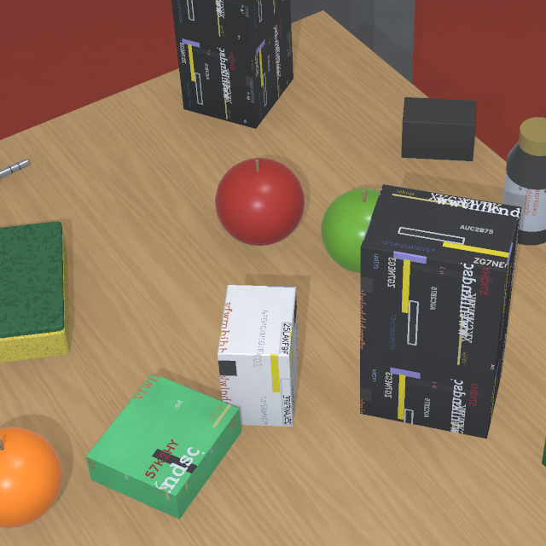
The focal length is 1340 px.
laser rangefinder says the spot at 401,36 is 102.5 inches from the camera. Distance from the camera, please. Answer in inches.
102.5
